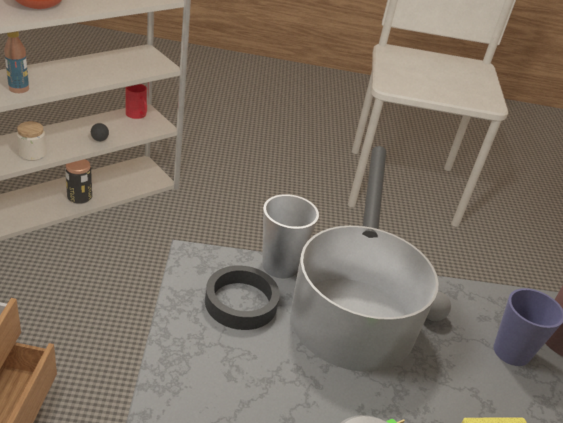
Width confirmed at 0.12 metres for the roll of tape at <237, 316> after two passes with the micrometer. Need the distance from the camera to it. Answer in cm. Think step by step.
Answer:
True span = 12.0 cm (as stated)
Edge pixels: (206, 291), (277, 303)
Span in the image = √((277 − 206)² + (303 − 291)²) = 72 px
Focal length ≈ 670 px
Distance = focal length × true span ÷ span in the image = 670 × 12.0 ÷ 72 = 111.7 cm
